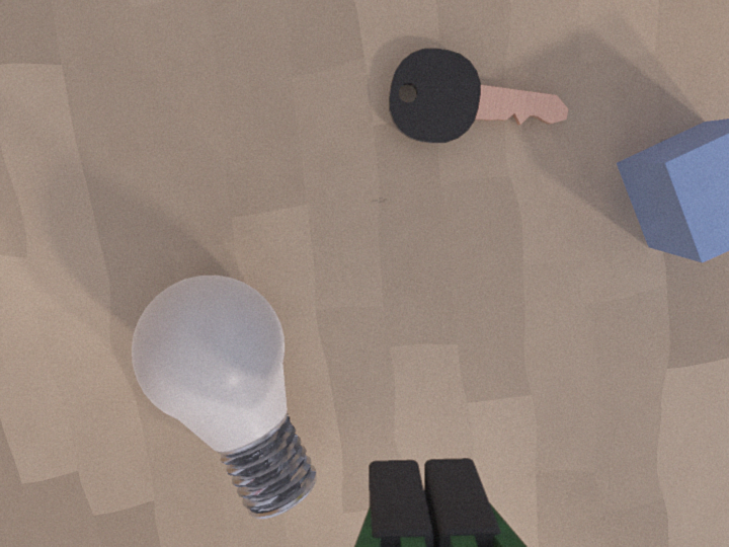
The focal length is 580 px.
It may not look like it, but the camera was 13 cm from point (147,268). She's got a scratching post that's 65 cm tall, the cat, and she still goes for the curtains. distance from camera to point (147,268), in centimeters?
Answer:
13 cm
